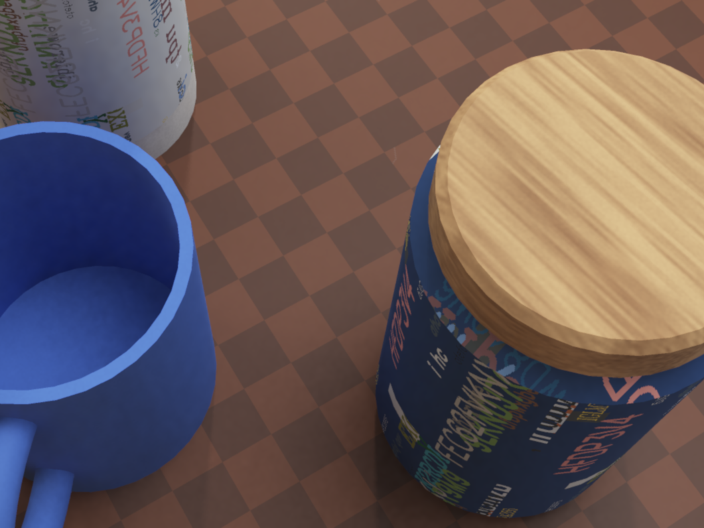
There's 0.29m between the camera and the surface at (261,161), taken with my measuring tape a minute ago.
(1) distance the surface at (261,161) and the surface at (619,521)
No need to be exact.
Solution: 0.13m
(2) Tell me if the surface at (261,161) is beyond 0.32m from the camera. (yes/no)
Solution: No
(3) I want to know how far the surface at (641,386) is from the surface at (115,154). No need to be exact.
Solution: 0.12m
